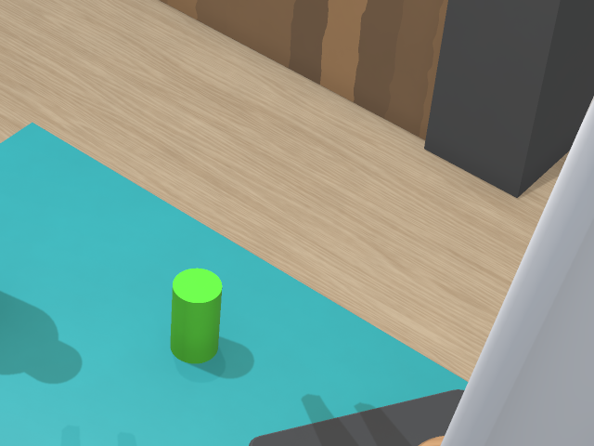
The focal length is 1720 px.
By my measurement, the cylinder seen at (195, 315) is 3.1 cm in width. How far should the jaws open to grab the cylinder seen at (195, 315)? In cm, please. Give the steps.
Physical span = 3.1 cm, as given
There's nothing to calculate: the width is 3.1 cm.
